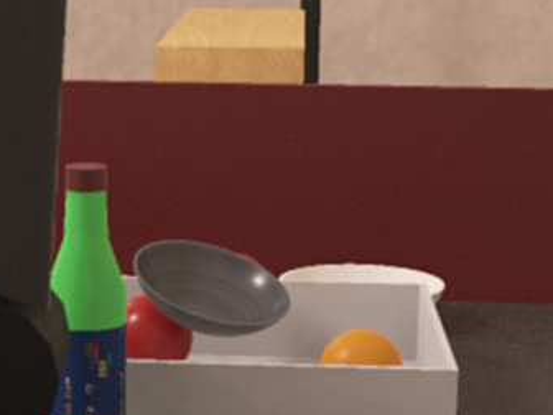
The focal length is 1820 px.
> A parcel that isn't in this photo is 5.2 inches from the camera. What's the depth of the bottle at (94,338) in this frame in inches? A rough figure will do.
The scene depth at the bottle at (94,338) is 52 inches.
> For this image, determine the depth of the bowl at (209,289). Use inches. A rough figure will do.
Relative to the camera, the bowl at (209,289) sits at a depth of 64 inches.
